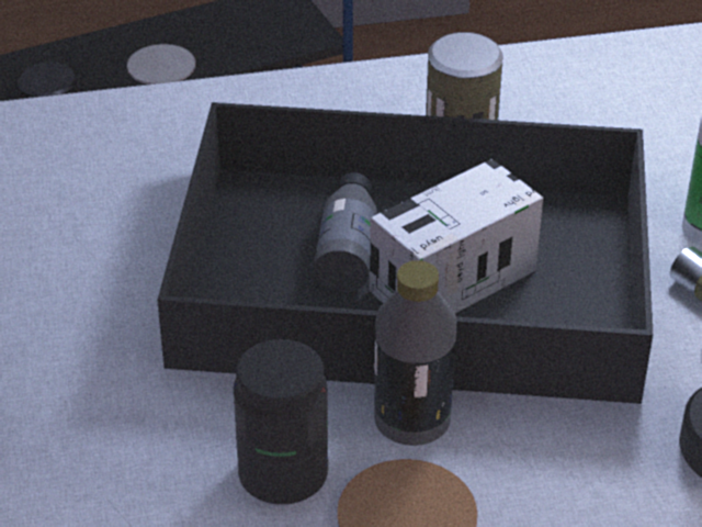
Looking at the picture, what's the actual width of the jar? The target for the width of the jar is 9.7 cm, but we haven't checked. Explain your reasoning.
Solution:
Depth ~ 119.8 cm
Opposite edges: (235, 422), (327, 422)
Size in the image = 327 - 235 = 92 px
Focal length ~ 1680 px
Real size = depth * size in the image / focal length = 119.8 * 92 / 1680 = 6.6 cm
